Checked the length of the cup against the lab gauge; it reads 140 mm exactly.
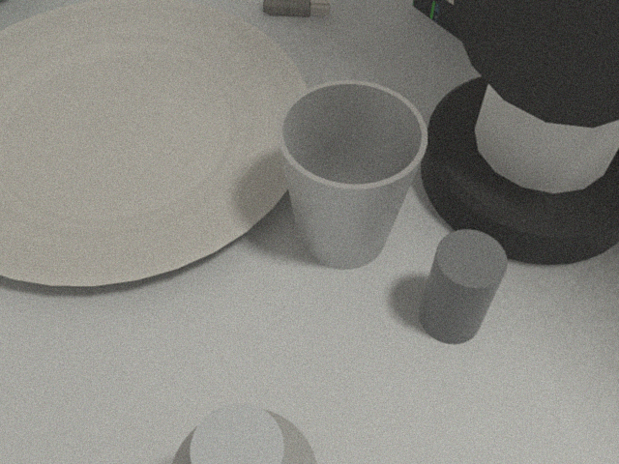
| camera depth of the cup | 543 mm |
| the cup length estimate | 140 mm |
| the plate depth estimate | 617 mm |
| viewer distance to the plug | 723 mm |
